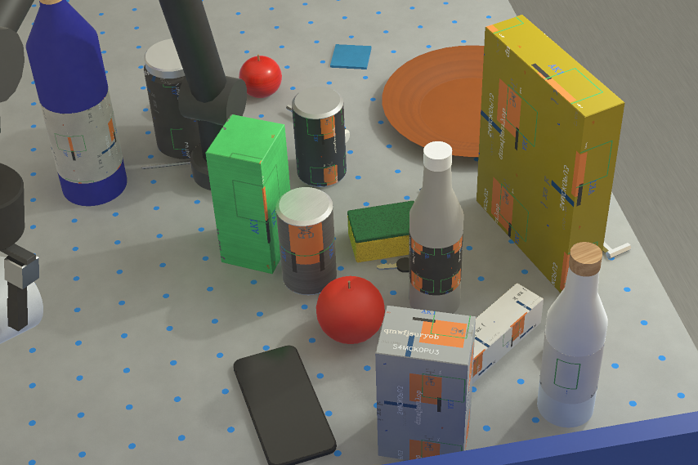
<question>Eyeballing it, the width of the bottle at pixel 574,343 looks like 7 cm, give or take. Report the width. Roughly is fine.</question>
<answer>6 cm</answer>
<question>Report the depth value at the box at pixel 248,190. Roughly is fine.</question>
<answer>140 cm</answer>
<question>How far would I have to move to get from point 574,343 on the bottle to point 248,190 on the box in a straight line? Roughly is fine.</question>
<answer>42 cm</answer>
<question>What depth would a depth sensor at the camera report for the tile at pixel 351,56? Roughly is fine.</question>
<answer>181 cm</answer>
